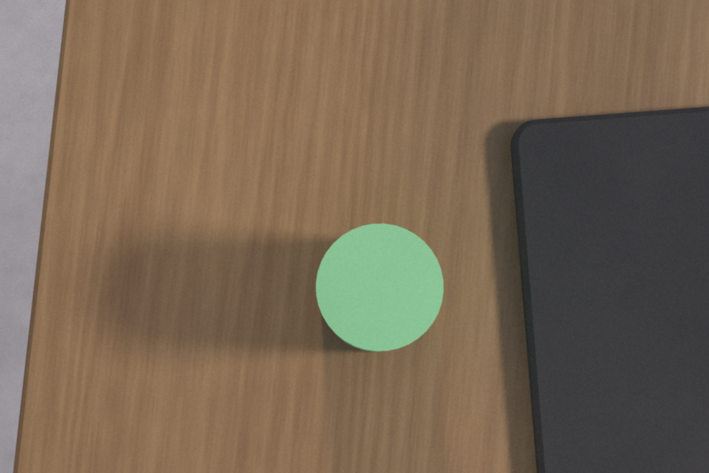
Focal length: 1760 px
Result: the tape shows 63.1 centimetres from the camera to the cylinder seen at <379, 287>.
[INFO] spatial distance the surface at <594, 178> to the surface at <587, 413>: 9.4 centimetres.
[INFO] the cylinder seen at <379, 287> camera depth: 63.1 centimetres.
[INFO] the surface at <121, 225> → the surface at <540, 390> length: 18.2 centimetres.
